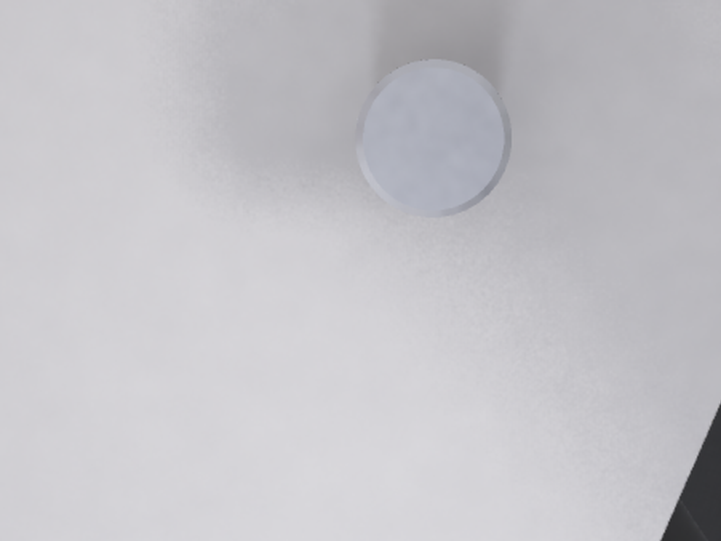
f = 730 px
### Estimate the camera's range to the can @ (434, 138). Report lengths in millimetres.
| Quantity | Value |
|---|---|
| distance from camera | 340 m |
Roughly 338 millimeters. The 340 m figure must have the wrong number or unit.

